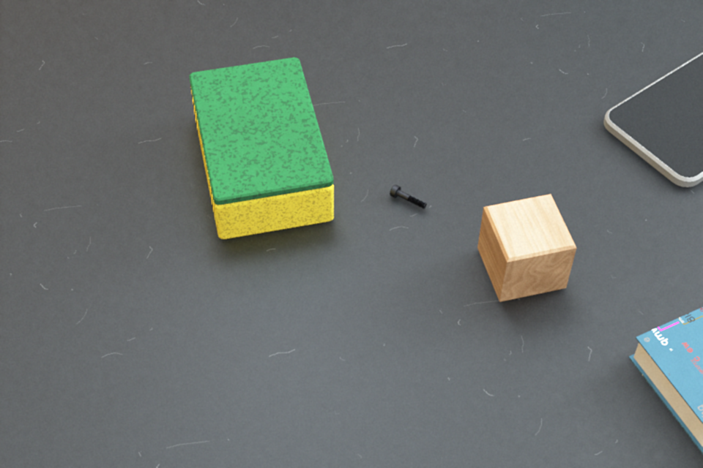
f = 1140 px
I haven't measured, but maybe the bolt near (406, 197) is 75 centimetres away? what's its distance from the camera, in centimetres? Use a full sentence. The bolt near (406, 197) has a depth from the camera of 68.1 centimetres.
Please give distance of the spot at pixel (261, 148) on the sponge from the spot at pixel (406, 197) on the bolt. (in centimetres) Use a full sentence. From the spot at pixel (261, 148) on the sponge to the spot at pixel (406, 197) on the bolt it is 9.2 centimetres.
